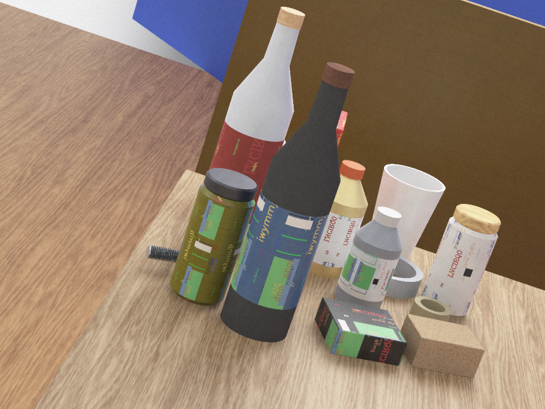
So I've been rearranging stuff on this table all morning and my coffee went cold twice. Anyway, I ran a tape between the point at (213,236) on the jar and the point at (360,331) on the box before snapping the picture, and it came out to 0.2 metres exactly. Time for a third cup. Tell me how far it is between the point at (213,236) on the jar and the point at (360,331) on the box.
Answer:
0.2 metres
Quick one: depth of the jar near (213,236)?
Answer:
Roughly 1.45 metres
